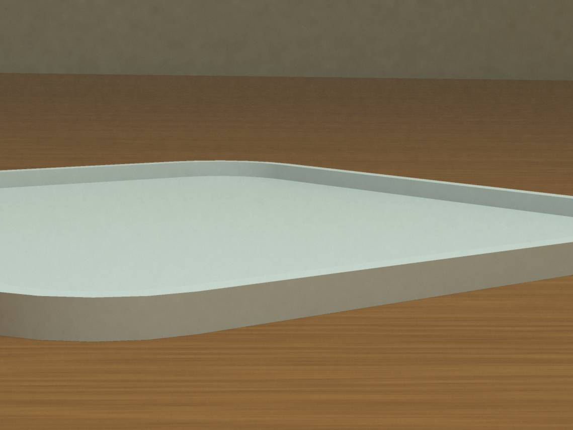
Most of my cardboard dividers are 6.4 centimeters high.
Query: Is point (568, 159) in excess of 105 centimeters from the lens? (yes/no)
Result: no
